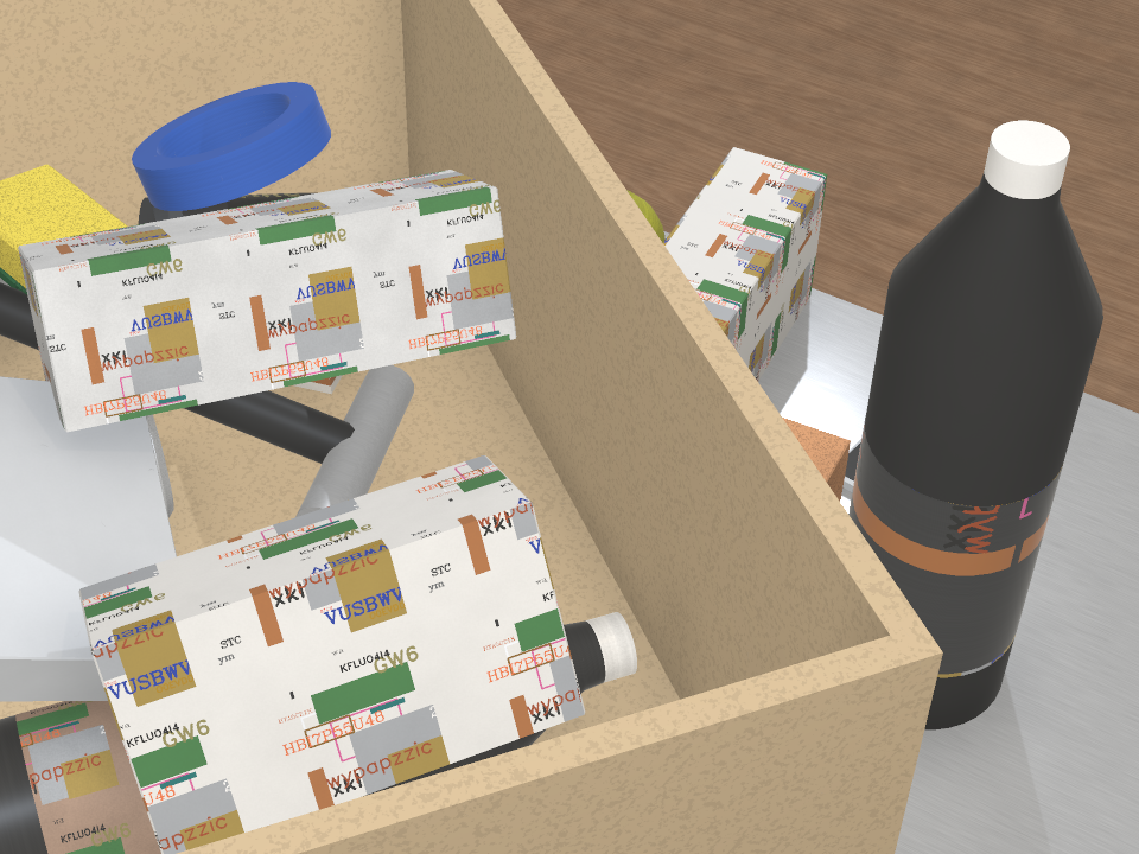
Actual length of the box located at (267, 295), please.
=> Roughly 20.6 cm.
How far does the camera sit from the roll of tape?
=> That's 96.8 cm.
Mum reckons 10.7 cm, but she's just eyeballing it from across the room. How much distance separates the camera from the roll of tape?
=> Close to 96.8 cm.
